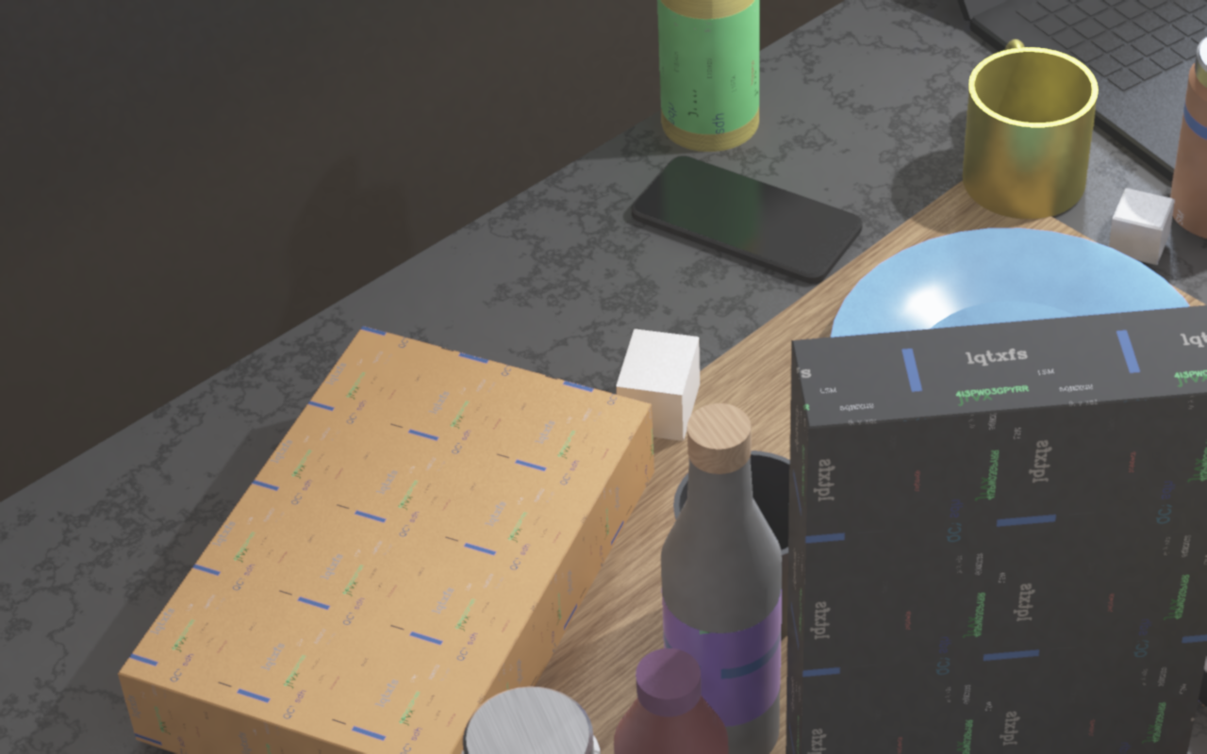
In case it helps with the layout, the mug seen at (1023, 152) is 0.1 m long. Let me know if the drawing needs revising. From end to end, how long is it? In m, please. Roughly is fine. 0.1 m.
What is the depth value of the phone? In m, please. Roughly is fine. That's 1.5 m.
